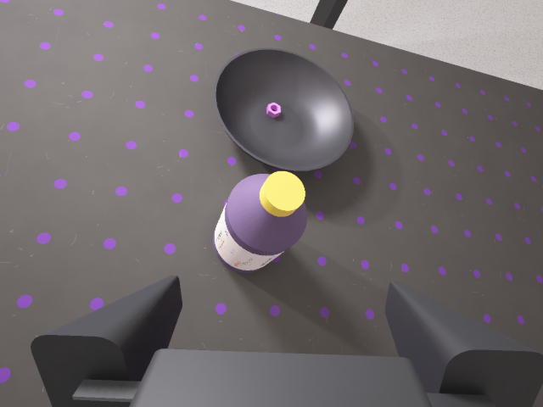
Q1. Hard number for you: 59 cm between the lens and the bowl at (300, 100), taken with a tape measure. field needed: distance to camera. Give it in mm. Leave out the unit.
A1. 590

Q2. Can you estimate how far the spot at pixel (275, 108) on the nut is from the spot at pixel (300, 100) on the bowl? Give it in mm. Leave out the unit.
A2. 57

